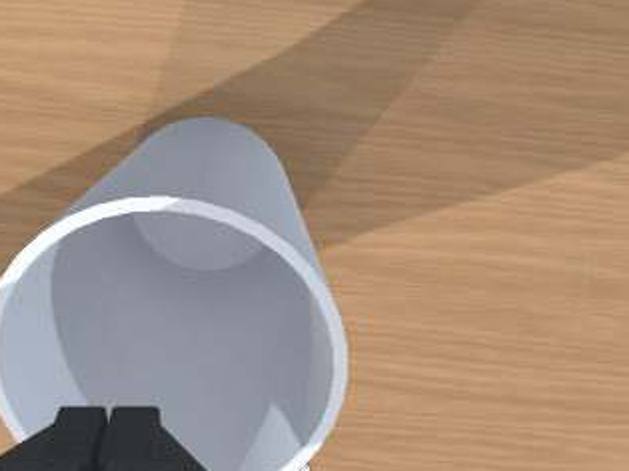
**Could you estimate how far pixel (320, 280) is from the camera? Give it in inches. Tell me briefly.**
The distance between the lens and pixel (320, 280) is 7.2 inches.

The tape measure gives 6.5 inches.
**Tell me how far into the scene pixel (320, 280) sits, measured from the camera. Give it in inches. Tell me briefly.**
The z-distance from the camera to pixel (320, 280) is 6.5 inches.

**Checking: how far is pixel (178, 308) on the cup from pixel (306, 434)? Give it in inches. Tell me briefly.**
The Euclidean distance from pixel (178, 308) on the cup to pixel (306, 434) measures 3.1 inches.

